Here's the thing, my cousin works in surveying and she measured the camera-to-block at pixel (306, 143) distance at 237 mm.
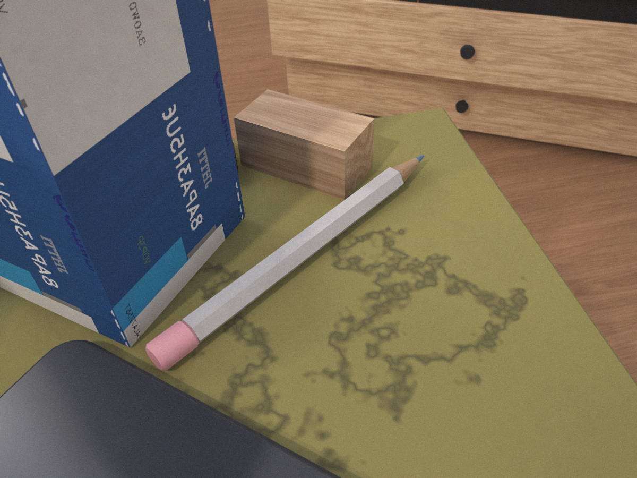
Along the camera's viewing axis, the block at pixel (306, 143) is 237 mm out.
